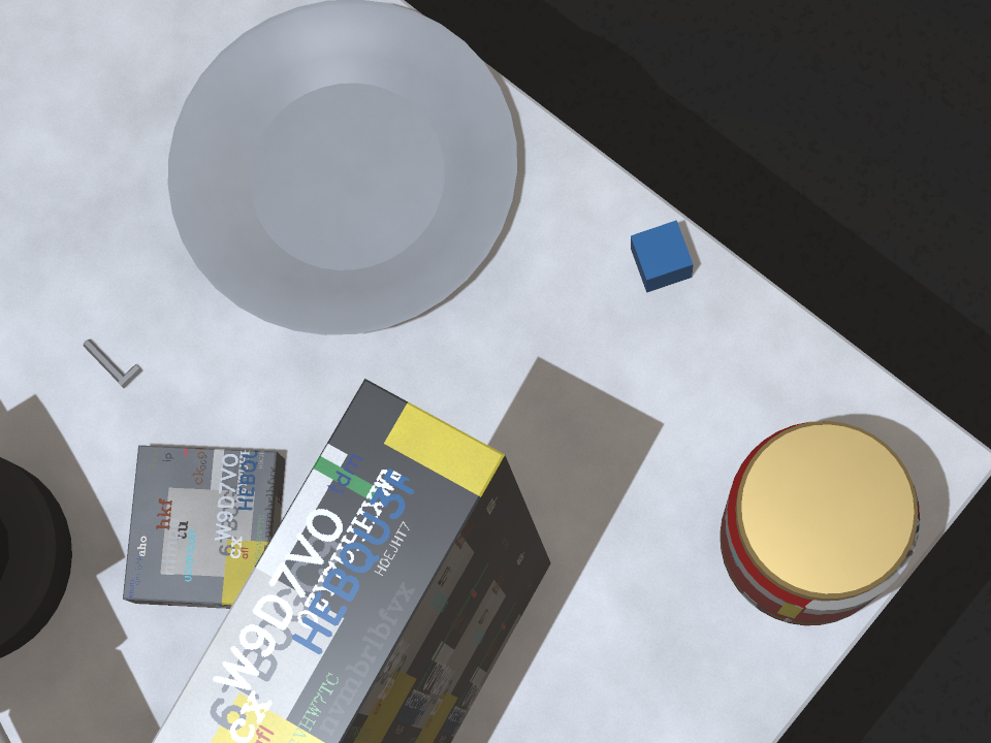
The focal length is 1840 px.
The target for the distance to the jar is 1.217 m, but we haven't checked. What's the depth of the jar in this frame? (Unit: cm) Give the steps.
Real size ≈ 8.6 cm
Endpoints: (729, 496), (913, 552)
Size in pixels = √((913 − 729)² + (552 − 496)²) = 192 px
Depth = focal length × real size ÷ size in pixels = 1840 × 8.6 ÷ 192 = 82.4 cm
